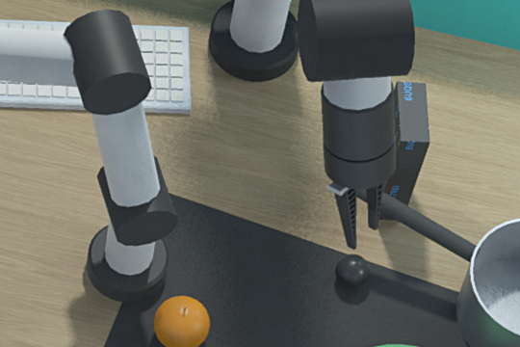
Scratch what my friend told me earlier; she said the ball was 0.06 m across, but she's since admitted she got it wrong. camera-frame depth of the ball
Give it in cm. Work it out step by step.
Physical span ≈ 4.1 cm
Opposite edges: (337, 263), (367, 278)
Apparent span = √((367 − 337)² + (278 − 263)²) = 34 px
Focal length ≈ 2200 px
Depth = focal length × physical span ÷ apparent span = 2200 × 4.1 ÷ 34 = 265.3 cm
